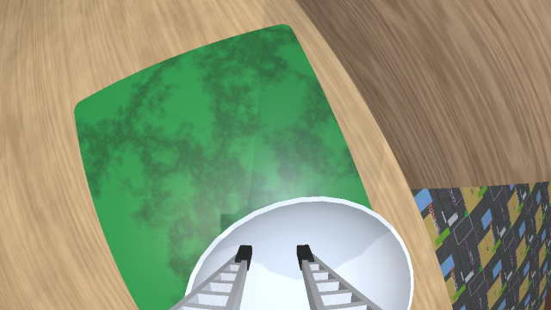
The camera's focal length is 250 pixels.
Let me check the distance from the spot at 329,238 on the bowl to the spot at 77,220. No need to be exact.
0.24 m
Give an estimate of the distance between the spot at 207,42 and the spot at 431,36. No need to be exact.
0.49 m
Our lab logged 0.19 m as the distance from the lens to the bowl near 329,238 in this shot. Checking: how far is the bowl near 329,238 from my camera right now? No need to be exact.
0.19 m
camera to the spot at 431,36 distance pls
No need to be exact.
0.42 m
